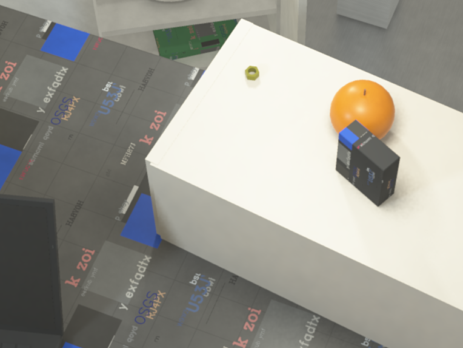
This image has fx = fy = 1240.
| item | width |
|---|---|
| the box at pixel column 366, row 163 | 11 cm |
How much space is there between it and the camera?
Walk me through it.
Real size: about 11.0 cm, as given
Endpoints: (338, 138), (394, 187)
Apparent size = sqrt((394 - 338)^2 + (187 - 138)^2) = 74 px
Depth = focal length * real size / apparent size = 1240 * 11.0 / 74 = 184.3 cm
